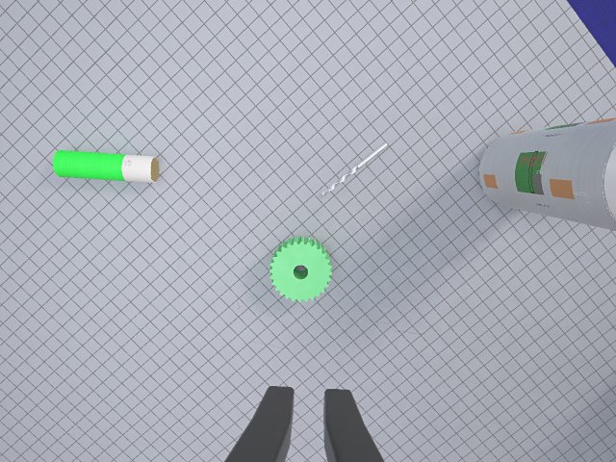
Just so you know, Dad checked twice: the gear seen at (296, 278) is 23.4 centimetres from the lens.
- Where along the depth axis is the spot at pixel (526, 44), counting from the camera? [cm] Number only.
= 23.2
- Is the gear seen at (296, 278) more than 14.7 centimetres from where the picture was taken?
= Yes
